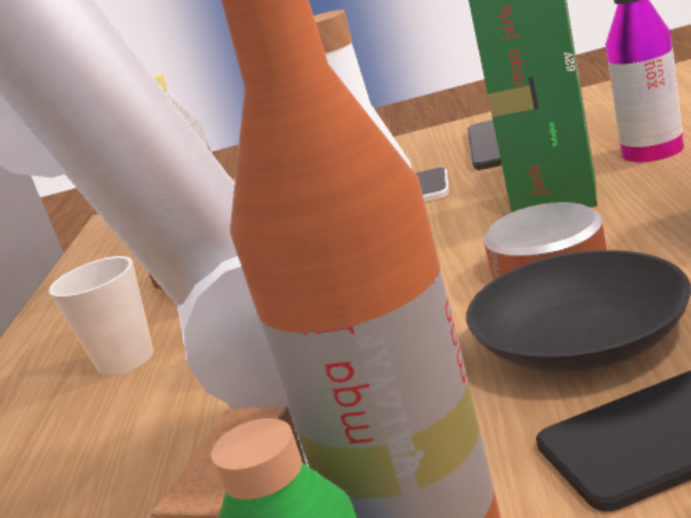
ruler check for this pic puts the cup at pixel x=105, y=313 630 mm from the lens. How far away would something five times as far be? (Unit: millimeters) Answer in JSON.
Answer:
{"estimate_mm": 3150}
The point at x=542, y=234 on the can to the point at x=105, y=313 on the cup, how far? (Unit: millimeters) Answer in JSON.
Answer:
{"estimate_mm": 305}
